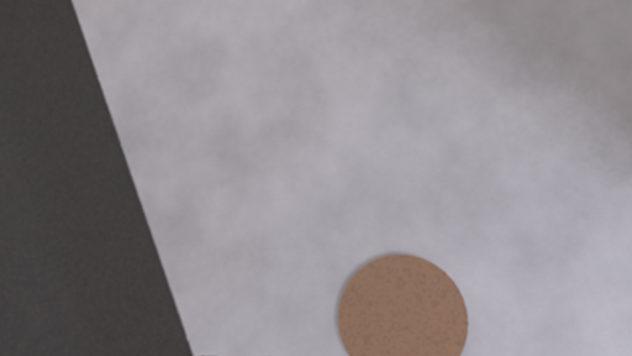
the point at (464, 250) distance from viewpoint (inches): 15.8
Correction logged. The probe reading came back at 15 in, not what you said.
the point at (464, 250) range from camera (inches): 15
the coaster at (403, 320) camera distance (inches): 14.9
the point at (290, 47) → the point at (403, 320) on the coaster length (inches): 8.5
